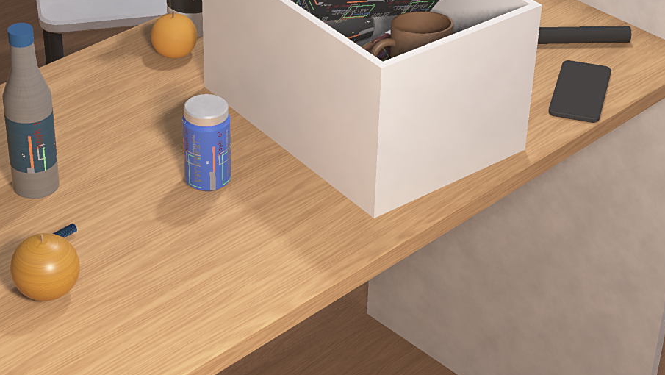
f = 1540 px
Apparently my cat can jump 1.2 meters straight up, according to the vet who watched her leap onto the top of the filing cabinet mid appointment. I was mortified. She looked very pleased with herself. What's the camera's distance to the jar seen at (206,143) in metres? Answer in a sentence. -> I'd estimate 1.92 meters.
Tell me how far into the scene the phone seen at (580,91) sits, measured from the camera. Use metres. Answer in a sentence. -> That's 2.17 meters.
